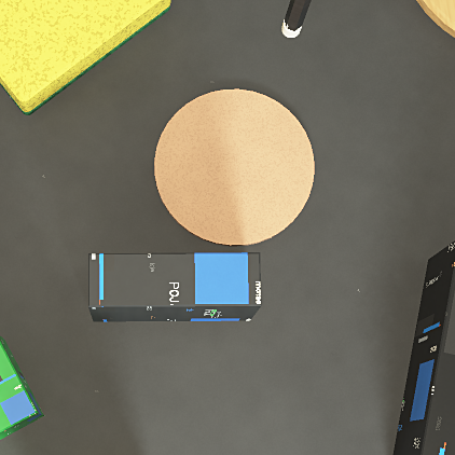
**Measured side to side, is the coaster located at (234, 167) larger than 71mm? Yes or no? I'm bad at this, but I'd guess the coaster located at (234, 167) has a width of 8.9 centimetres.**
Yes.

